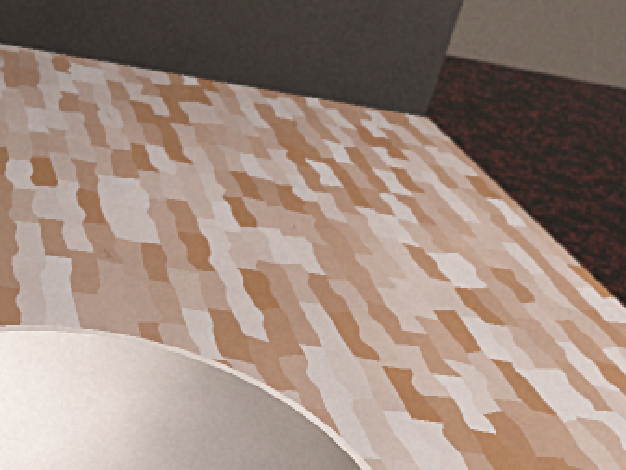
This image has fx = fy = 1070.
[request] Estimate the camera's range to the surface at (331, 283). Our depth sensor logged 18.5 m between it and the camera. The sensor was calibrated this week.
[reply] I think there's been a mix-up: it looks like 18.5 inches, not 18.5 m.
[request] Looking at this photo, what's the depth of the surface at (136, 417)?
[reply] Estimated at 11.9 inches.
